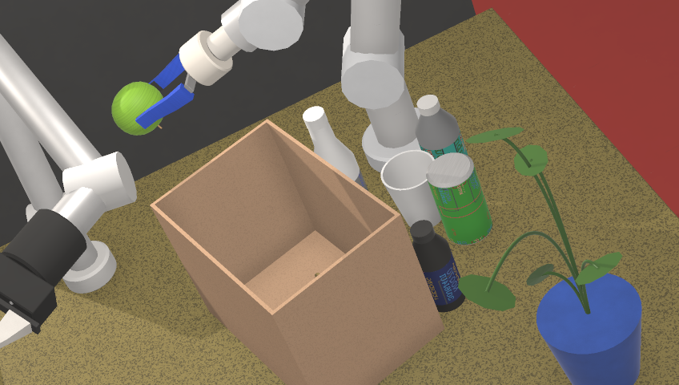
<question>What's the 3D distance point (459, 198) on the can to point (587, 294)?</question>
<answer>Around 0.27 meters.</answer>
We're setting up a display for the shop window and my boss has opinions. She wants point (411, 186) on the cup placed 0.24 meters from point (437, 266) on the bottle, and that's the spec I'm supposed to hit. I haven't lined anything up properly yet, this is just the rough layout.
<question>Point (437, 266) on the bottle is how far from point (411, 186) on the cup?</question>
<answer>About 0.22 meters apart.</answer>
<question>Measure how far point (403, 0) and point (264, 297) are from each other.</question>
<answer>I get 0.69 meters.</answer>
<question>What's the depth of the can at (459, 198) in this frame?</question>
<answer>It's about 1.84 meters away.</answer>
